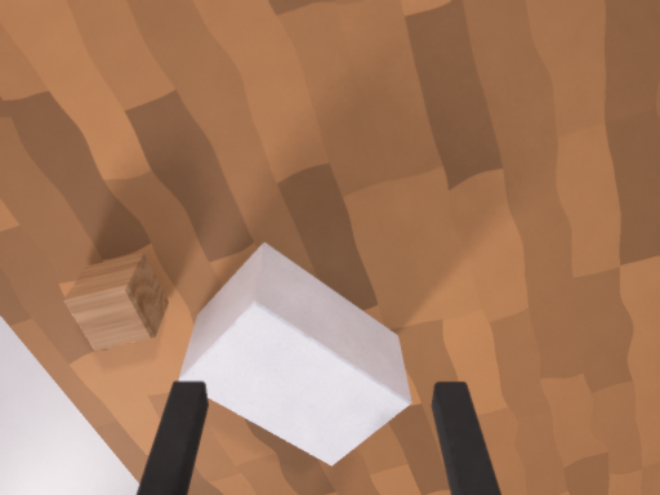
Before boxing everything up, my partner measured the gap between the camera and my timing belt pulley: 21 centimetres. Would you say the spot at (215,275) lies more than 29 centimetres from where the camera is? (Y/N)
N
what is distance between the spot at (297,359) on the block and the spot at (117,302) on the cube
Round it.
7 centimetres
